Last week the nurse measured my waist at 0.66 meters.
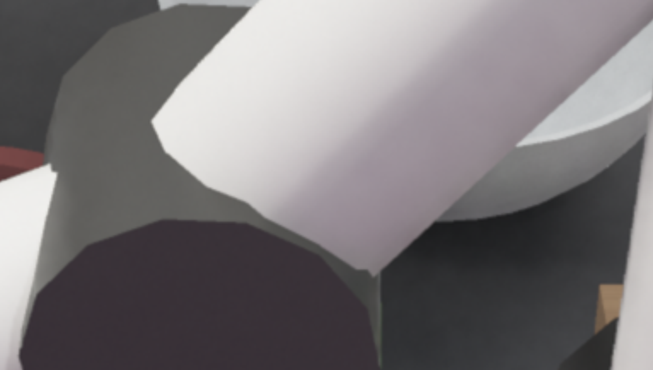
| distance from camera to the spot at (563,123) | 1.163 meters. |
